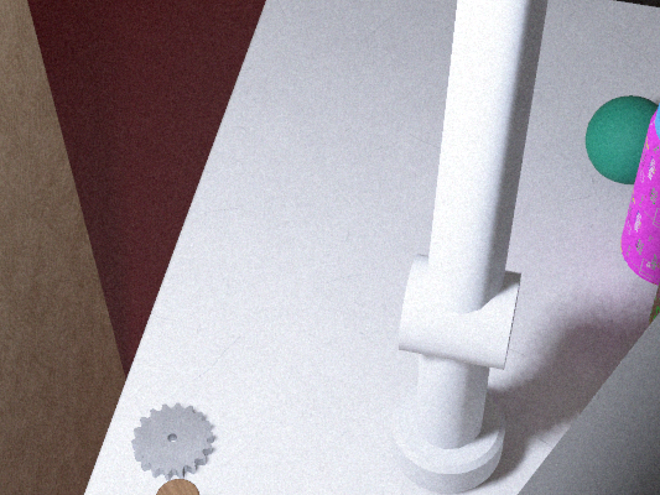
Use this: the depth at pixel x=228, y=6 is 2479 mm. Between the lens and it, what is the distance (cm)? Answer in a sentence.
The range from the camera to pixel x=228, y=6 is 247.9 centimetres.
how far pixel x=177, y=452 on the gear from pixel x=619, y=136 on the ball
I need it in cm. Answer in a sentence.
The Euclidean distance from pixel x=177, y=452 on the gear to pixel x=619, y=136 on the ball measures 38.7 centimetres.
